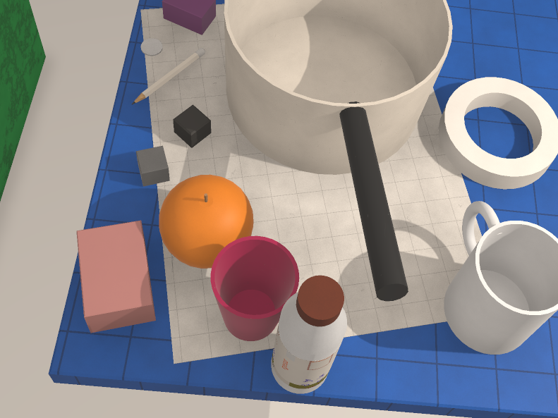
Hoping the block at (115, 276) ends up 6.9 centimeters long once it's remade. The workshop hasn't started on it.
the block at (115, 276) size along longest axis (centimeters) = 8
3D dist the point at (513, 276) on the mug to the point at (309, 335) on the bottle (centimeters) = 23.7
